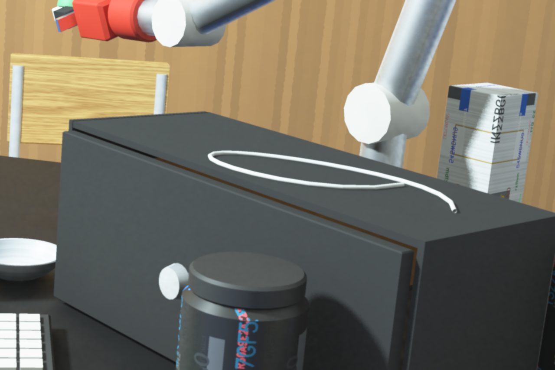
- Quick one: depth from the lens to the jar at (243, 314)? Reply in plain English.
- The jar at (243, 314) is at a depth of 27.6 inches.
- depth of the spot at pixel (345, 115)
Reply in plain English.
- In camera coordinates, the spot at pixel (345, 115) has a depth of 47.1 inches.
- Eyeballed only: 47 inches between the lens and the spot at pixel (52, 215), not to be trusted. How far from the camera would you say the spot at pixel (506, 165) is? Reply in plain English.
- The camera is separated from the spot at pixel (506, 165) by 48.1 inches.
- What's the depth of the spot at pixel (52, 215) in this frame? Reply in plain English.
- The camera sees the spot at pixel (52, 215) at a depth of 51.4 inches.
